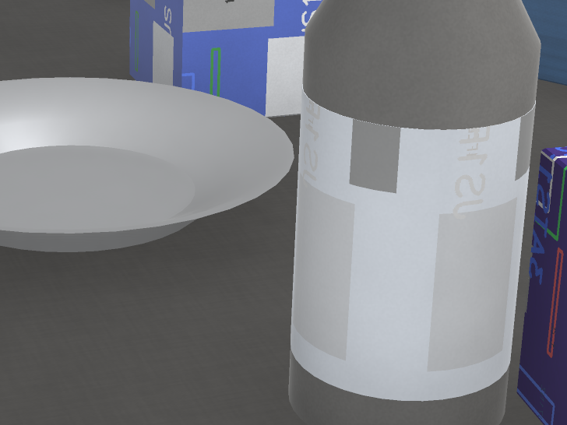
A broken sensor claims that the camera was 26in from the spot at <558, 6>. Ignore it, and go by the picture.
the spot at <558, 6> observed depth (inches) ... 27.3
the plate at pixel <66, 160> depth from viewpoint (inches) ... 23.1
